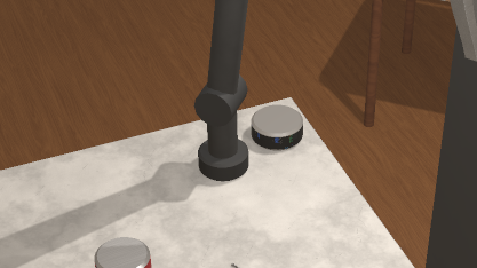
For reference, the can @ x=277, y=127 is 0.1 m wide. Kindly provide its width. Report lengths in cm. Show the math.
True size ≈ 10.0 cm (as stated)
No estimate is needed, so the answer is 10.0 cm.
